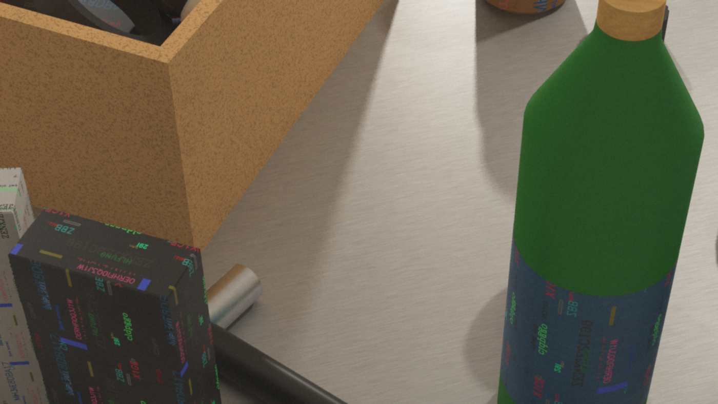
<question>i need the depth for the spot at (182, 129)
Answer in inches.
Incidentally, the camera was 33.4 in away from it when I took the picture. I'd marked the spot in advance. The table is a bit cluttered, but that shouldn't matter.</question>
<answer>33.4</answer>
